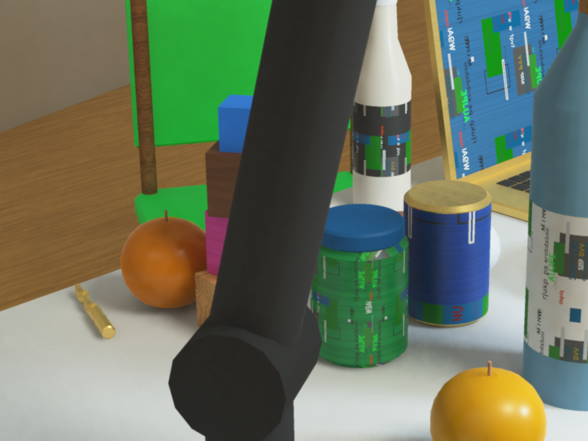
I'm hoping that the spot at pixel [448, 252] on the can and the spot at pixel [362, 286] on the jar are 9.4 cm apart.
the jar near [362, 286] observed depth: 111.8 cm.
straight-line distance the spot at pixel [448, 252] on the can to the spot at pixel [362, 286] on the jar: 10.5 cm.
